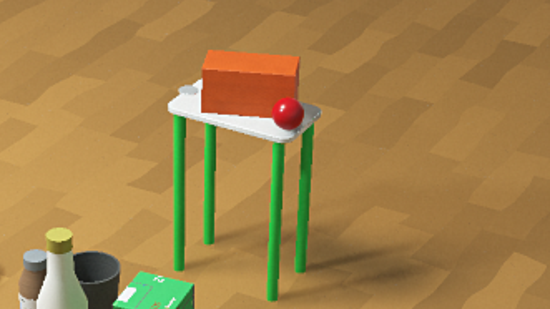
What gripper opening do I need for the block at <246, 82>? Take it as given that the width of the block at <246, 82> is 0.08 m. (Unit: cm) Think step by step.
Actual size ≈ 8.0 cm (your figure)
So the width is 8.0 cm.
